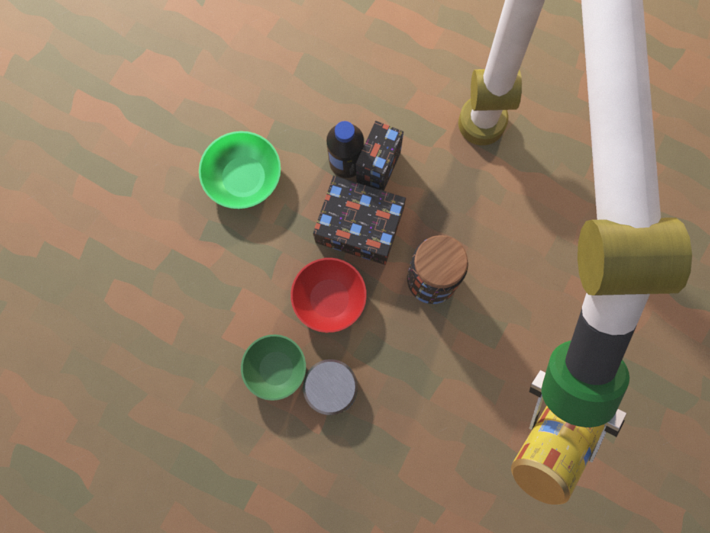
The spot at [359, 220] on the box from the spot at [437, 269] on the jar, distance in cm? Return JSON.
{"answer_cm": 16.8}
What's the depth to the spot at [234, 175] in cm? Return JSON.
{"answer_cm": 112.8}
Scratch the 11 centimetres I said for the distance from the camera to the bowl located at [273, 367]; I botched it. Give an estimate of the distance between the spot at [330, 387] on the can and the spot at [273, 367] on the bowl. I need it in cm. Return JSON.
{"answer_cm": 10.4}
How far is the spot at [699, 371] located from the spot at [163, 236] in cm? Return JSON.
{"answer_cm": 90.2}
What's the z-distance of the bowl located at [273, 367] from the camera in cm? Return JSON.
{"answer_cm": 105.6}
